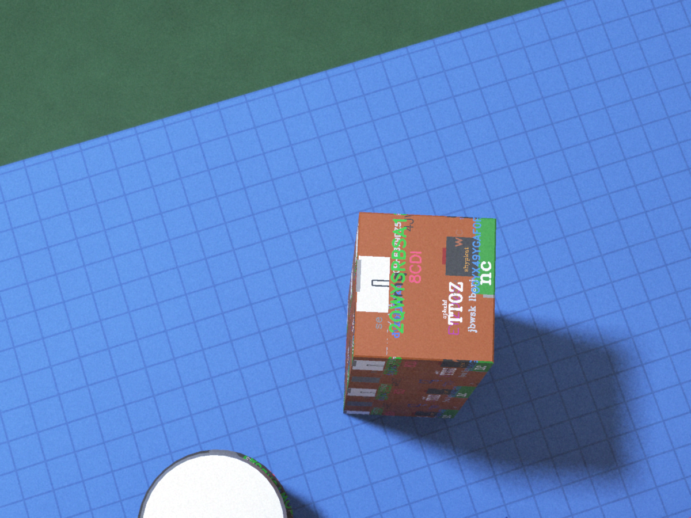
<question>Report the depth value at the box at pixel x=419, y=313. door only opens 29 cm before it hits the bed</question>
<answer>73 cm</answer>
